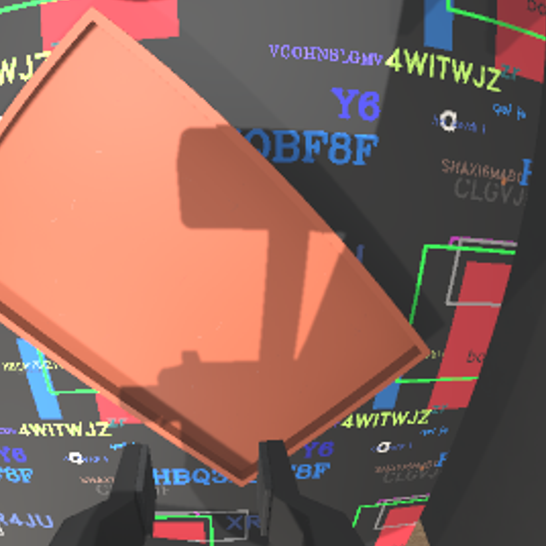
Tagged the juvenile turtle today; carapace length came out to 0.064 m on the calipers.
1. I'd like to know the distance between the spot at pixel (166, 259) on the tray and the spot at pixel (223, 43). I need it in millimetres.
109
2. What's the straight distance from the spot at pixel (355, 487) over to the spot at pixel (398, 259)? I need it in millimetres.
185
